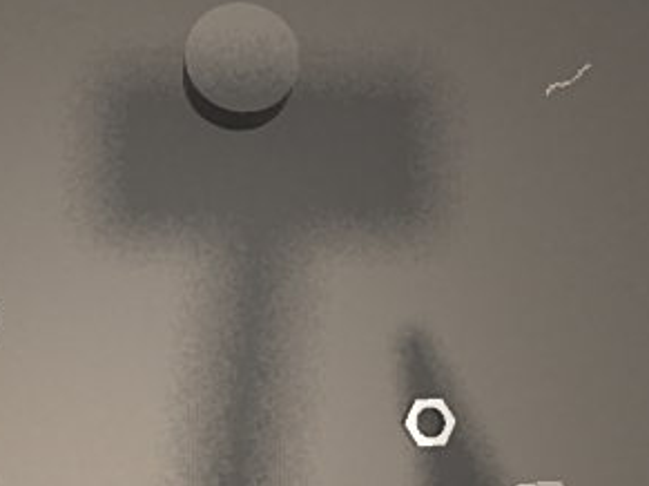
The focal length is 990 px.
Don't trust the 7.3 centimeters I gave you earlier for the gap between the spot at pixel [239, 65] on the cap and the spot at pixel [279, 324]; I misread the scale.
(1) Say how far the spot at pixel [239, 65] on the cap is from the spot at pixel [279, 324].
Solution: about 5.6 centimeters
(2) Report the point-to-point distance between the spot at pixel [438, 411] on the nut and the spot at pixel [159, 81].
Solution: about 9.5 centimeters
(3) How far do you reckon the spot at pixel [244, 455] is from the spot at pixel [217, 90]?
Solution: about 7.7 centimeters
